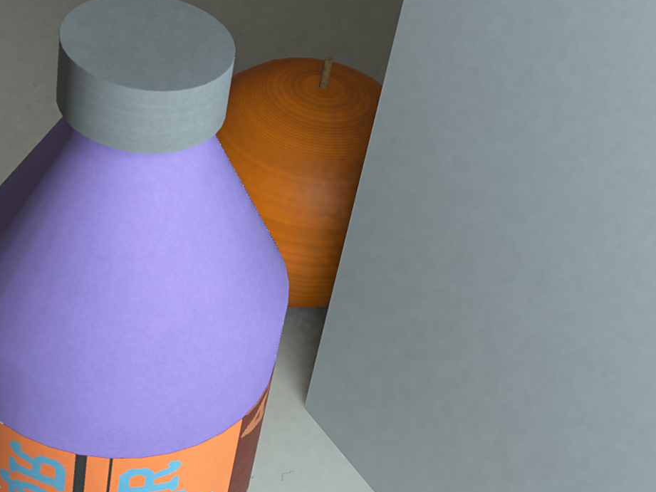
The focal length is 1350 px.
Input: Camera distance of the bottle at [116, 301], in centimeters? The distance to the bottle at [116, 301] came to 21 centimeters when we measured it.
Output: 21
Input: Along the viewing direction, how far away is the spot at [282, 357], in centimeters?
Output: 37.8
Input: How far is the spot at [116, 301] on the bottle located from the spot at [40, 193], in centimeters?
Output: 2.1
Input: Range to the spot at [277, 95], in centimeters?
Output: 35.9
